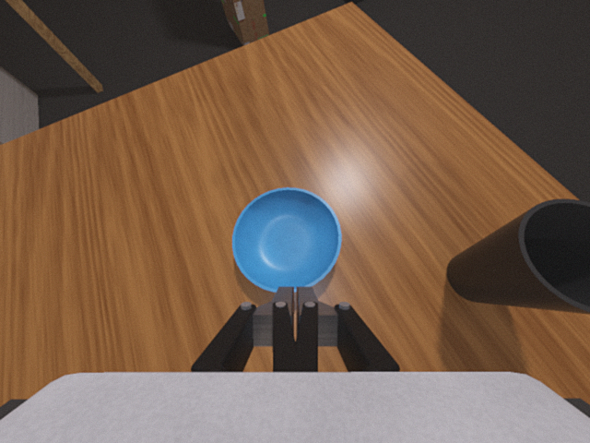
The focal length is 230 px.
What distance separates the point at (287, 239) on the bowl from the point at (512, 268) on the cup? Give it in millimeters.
about 191 millimetres
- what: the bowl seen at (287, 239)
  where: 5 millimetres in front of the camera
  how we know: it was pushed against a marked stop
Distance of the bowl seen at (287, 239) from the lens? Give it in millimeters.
I think there's been a mix-up: it looks like 265 millimetres, not 5 millimetres.
